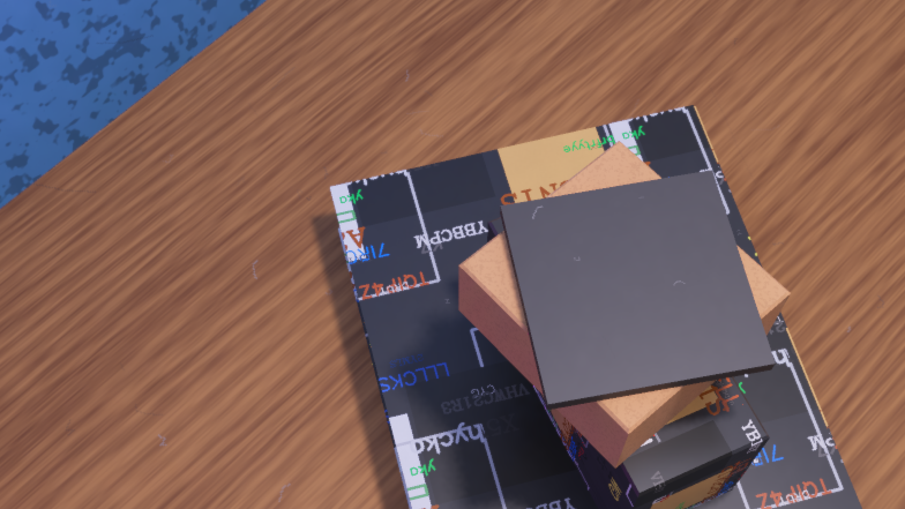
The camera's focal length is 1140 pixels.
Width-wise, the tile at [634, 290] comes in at 6cm.
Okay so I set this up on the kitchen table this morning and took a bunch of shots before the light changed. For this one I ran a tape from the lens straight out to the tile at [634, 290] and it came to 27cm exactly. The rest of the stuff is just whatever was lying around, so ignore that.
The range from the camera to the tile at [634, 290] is 27cm.
